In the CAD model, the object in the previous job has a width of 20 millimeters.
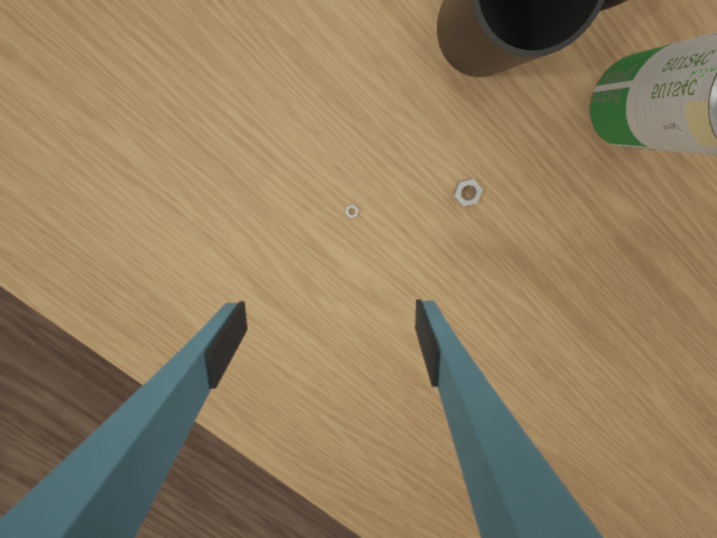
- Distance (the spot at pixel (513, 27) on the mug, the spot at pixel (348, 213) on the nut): 179 millimeters
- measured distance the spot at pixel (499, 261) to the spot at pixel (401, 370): 135 millimeters
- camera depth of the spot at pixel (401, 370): 394 millimeters
